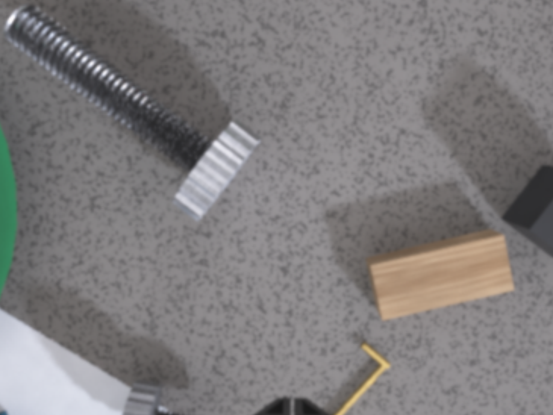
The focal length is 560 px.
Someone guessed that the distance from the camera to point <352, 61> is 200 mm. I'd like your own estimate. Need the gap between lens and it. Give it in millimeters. 272
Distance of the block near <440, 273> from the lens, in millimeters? 269
